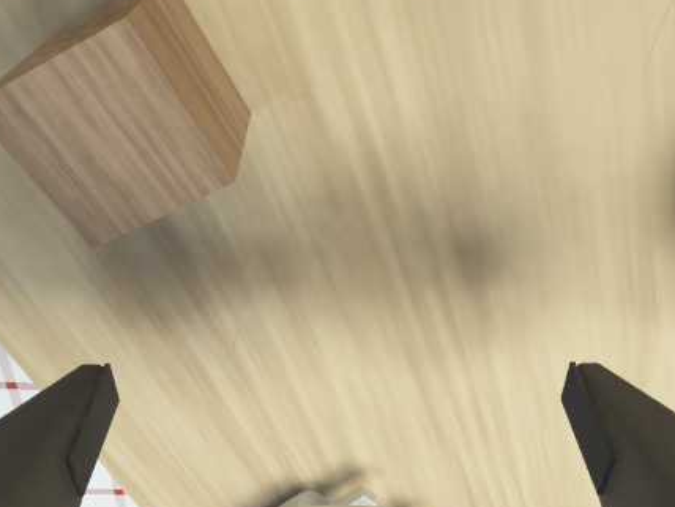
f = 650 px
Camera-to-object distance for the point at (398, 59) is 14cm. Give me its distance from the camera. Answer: It's 14cm.
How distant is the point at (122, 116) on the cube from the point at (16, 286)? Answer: Straight line: 8.4cm.
